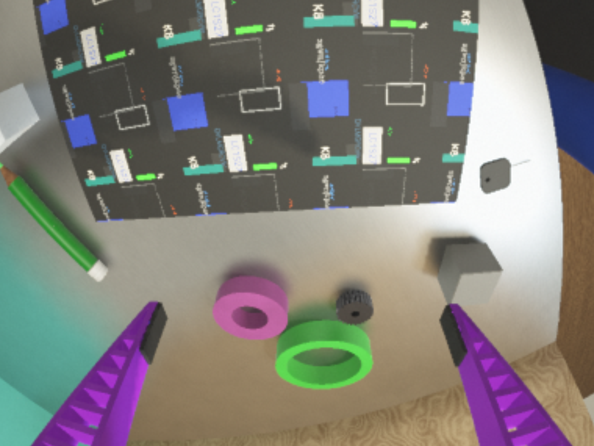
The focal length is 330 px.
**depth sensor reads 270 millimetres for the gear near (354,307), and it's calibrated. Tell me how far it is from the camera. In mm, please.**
270

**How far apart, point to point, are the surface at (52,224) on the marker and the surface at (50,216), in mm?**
7

